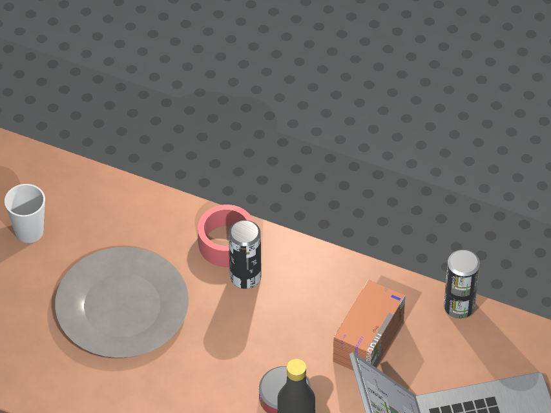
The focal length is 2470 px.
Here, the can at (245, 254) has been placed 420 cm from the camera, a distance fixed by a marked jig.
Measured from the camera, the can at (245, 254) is 420 cm away.
